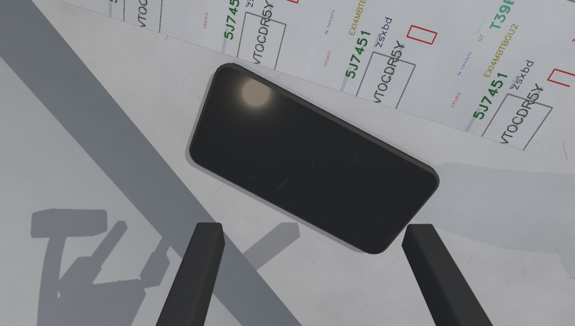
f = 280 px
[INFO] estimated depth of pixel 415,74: 6 inches
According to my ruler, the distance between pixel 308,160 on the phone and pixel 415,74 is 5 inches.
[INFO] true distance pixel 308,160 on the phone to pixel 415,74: 5 inches
